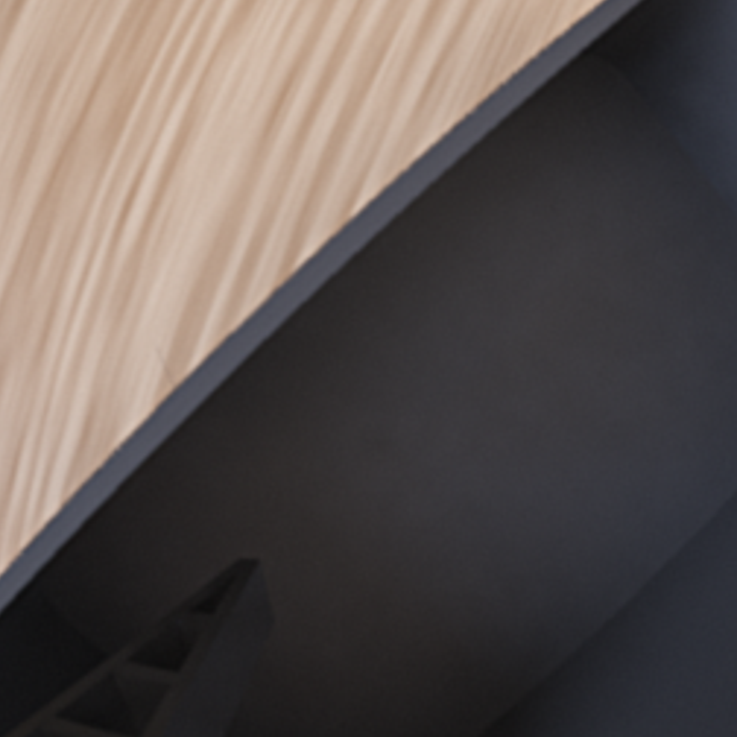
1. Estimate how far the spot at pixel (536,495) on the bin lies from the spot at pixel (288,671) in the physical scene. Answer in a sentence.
The distance from the spot at pixel (536,495) on the bin to the spot at pixel (288,671) is 6.9cm.
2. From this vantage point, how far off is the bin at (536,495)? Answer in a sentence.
The camera sees the bin at (536,495) at a depth of 15.7cm.
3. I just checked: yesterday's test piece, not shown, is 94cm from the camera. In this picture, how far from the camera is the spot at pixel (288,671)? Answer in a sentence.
The depth at the spot at pixel (288,671) is 16.2cm.
